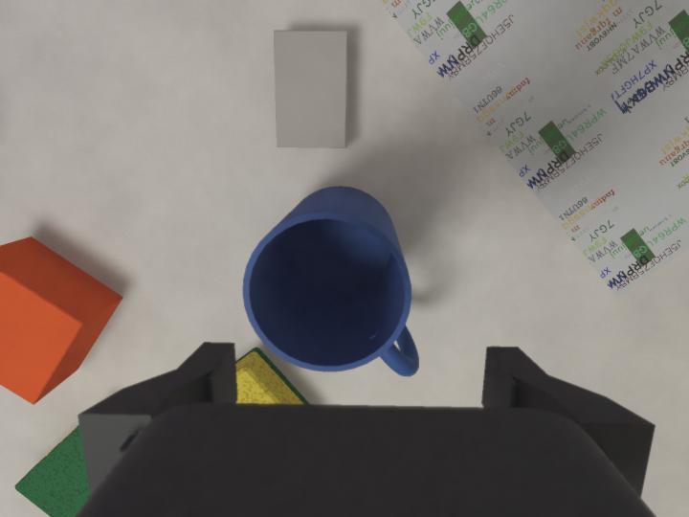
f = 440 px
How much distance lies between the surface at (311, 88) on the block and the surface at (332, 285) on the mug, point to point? 12.8cm
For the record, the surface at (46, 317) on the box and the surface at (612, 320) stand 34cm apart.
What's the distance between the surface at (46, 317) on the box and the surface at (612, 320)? 34cm
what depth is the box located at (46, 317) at 24.7cm
